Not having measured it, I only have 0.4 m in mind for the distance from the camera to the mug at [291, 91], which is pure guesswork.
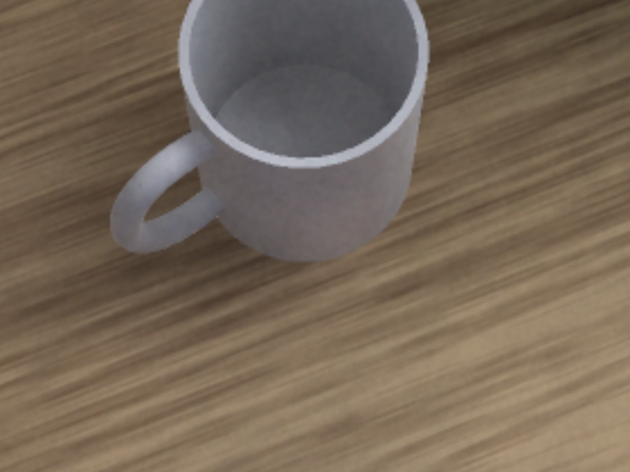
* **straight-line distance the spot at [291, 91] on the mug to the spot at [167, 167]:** 0.101 m
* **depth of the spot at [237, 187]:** 0.542 m
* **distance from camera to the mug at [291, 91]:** 0.609 m
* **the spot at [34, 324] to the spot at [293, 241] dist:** 0.091 m
